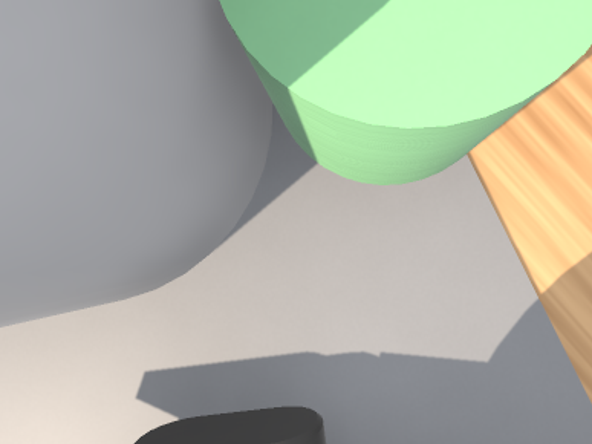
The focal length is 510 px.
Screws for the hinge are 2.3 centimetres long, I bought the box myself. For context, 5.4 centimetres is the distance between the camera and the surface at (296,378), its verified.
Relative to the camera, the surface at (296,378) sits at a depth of 5.4 centimetres.
